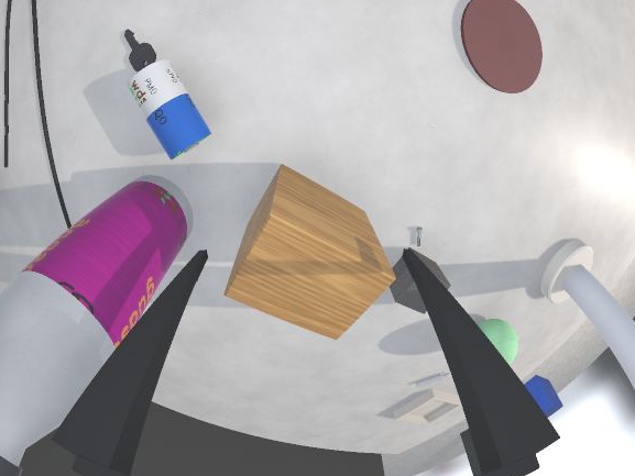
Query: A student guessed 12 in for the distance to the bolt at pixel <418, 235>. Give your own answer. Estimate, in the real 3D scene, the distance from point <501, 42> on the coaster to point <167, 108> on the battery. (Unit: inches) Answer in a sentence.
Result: As the crow flies, point <501, 42> on the coaster to point <167, 108> on the battery is 9.5 in.
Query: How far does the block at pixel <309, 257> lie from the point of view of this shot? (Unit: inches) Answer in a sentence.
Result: The block at pixel <309, 257> is at a depth of 5.2 in.
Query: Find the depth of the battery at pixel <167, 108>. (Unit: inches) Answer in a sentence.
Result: The depth of the battery at pixel <167, 108> is 5.5 in.
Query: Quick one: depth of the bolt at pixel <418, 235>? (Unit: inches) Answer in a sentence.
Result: The camera is separated from the bolt at pixel <418, 235> by 8.9 in.
